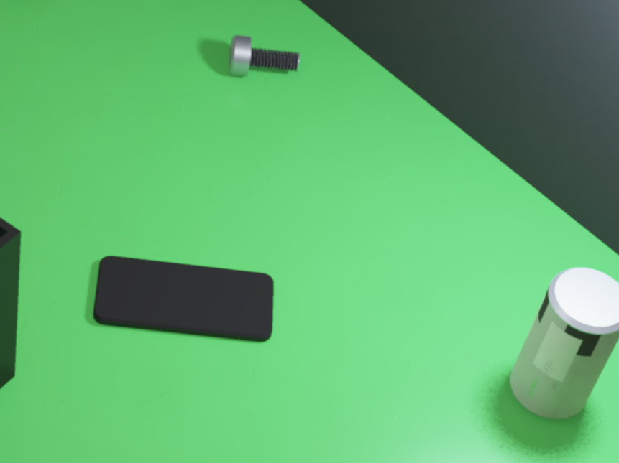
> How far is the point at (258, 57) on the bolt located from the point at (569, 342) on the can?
0.447 meters
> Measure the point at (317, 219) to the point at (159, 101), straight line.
0.194 meters
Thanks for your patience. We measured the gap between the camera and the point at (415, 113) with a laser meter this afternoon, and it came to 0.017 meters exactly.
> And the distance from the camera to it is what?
I think there's been a mix-up: it looks like 1.483 meters, not 0.017 meters.
